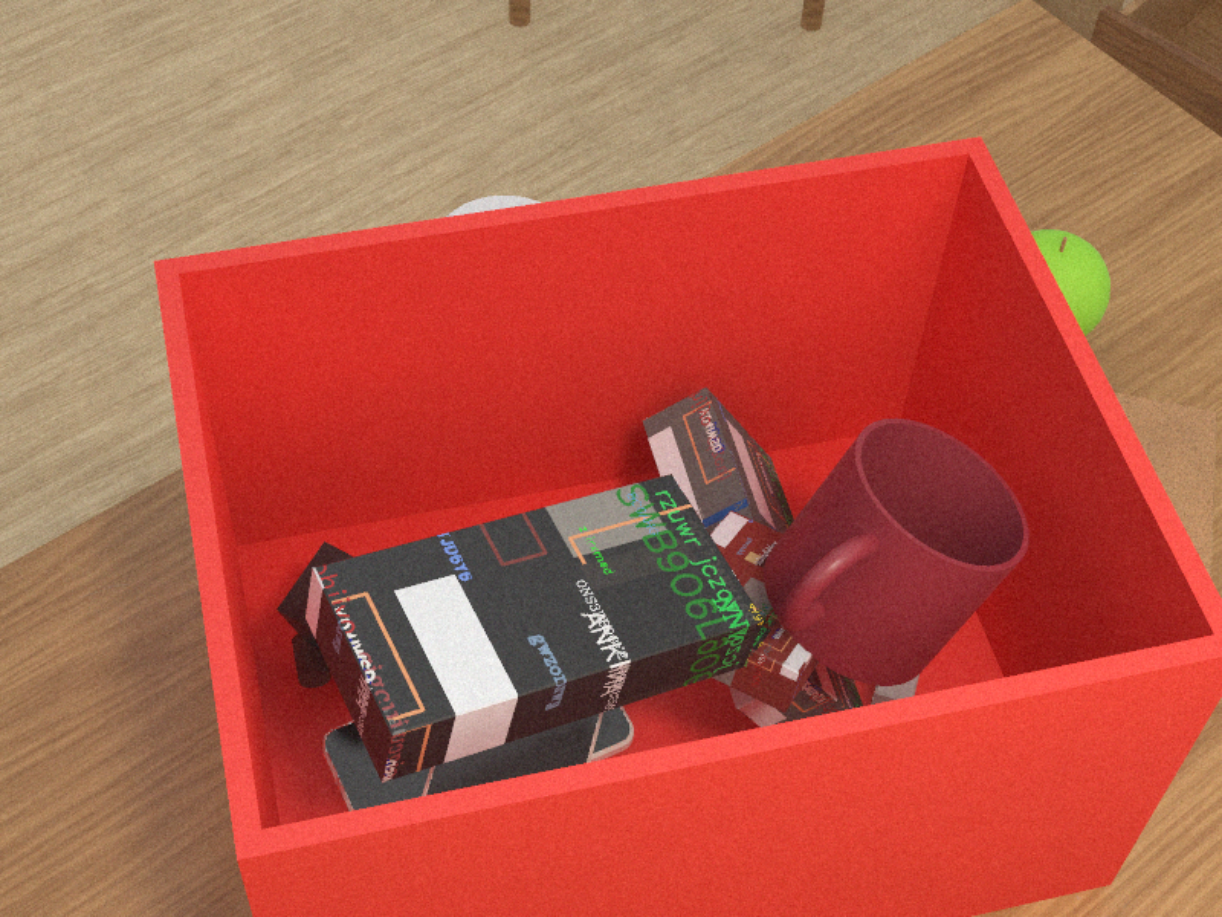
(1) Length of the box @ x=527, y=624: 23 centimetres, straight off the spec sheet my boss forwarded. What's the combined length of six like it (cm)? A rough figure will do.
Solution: 138 centimetres
